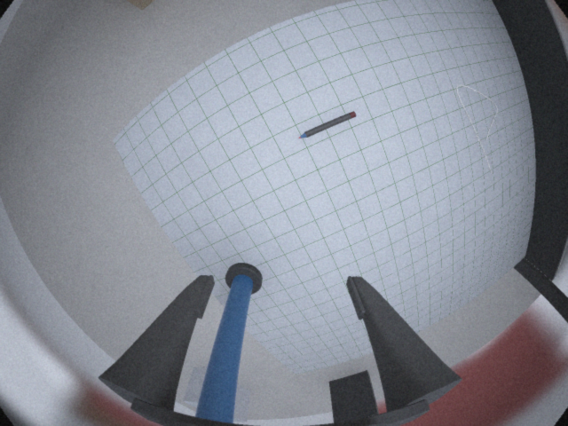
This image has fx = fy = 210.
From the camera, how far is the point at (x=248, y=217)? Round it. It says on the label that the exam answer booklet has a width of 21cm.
44cm.

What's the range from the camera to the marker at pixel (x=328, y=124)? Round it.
36cm.

